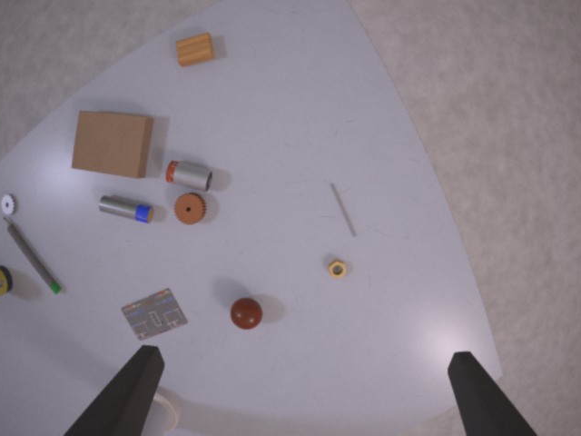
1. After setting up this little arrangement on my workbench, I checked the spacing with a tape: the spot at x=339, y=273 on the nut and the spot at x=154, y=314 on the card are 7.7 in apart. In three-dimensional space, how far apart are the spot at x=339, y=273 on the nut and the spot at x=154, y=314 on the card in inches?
7.7 in.
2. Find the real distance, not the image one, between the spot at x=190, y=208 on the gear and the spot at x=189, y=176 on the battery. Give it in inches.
About 1.4 in.
